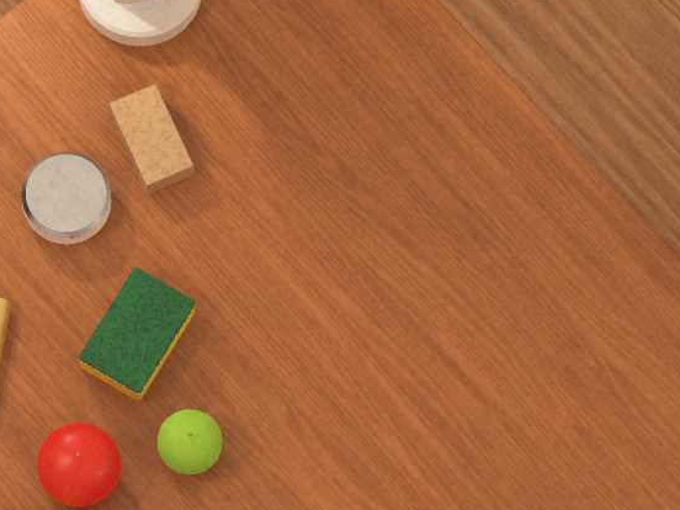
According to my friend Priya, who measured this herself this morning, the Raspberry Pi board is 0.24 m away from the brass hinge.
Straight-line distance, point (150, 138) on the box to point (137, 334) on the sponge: 0.2 m.
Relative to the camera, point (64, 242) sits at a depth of 3.31 m.
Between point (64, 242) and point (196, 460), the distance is 0.26 m.
